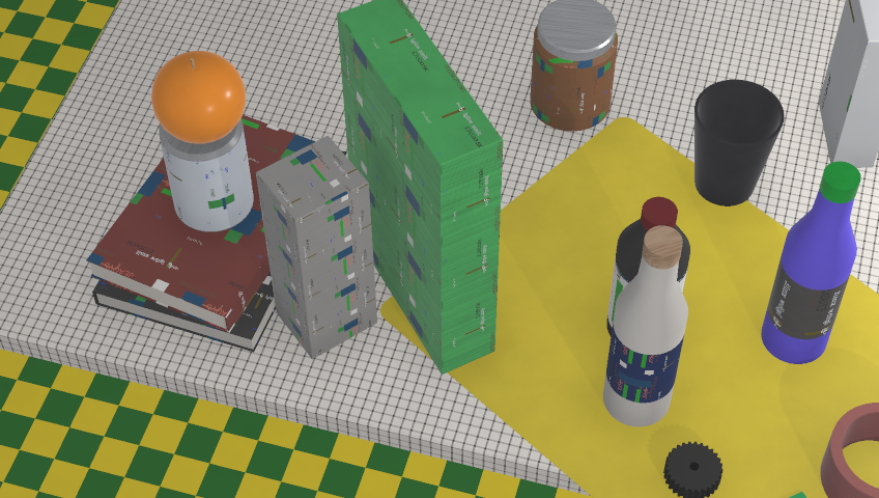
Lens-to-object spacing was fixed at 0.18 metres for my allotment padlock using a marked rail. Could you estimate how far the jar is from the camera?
1.58 metres.

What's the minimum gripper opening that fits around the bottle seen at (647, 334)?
0.06 metres.

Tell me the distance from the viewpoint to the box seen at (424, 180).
1.3 metres.

